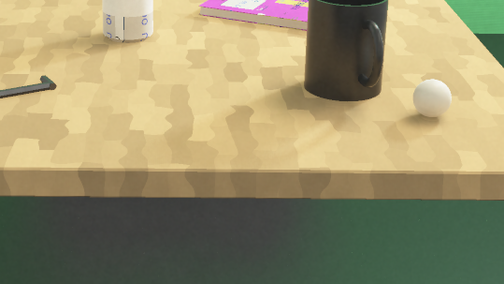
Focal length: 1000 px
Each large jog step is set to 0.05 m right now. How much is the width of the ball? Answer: Around 0.04 m
